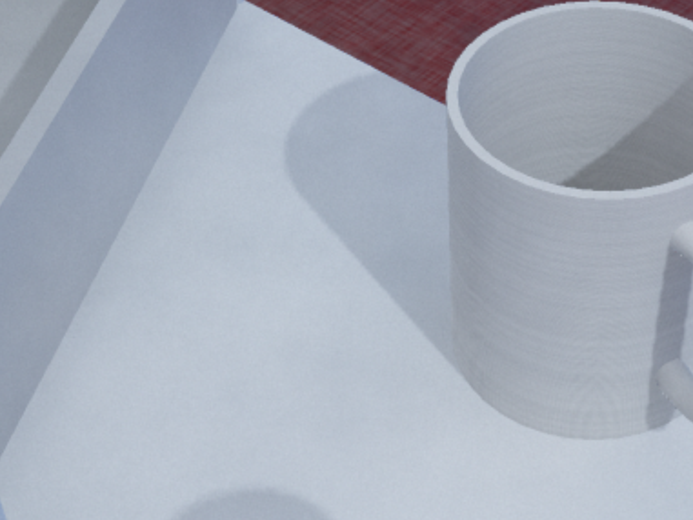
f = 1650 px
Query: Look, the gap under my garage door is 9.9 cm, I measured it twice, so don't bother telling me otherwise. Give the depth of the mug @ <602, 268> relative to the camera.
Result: 43.1 cm
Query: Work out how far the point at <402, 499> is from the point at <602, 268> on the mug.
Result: 9.2 cm
